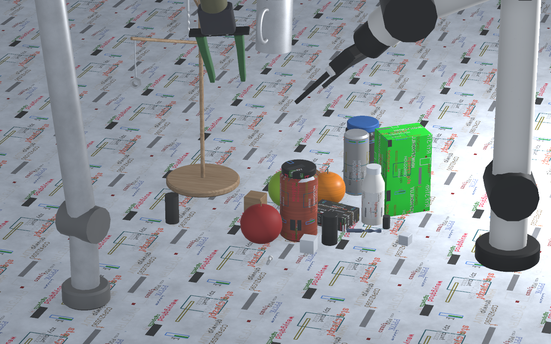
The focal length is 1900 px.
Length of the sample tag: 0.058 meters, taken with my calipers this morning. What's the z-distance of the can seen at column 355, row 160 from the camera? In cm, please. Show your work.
Actual size ≈ 14.1 cm
Edge pixels: (355, 195), (356, 128)
Apparent size = √((356 − 355)² + (195 − 128)²) = 67 px
Distance from the camera = focal length × actual size / apparent size = 1900 × 14.1 / 67 = 399.9 cm
